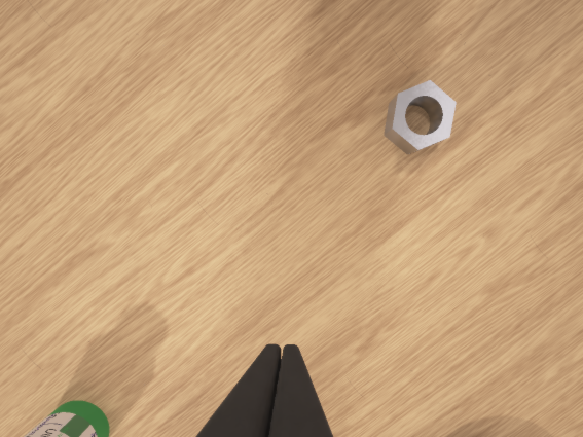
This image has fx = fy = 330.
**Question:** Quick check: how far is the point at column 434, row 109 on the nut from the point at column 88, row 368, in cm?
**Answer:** about 31.3cm

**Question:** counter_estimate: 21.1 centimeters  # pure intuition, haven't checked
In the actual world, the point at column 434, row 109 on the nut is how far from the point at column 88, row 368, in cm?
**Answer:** about 31.3cm

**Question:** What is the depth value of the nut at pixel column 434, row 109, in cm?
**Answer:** about 22.4cm

